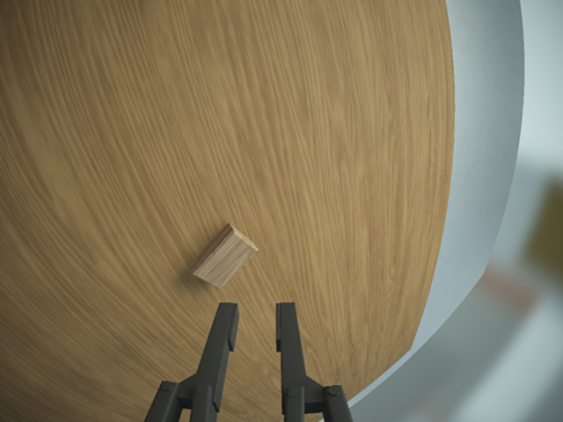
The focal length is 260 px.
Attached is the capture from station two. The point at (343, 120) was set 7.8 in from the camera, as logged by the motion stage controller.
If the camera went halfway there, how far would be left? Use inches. 3.9 in
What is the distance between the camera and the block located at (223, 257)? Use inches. 6.9 in
